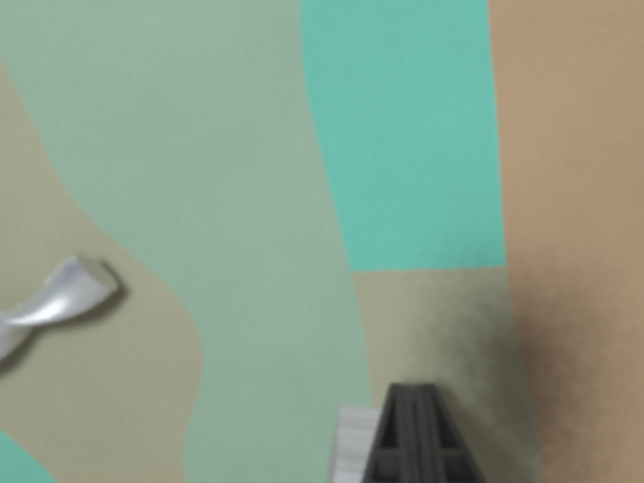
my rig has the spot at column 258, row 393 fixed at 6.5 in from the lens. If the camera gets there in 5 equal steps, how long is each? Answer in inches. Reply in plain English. That would be 1.3 in.
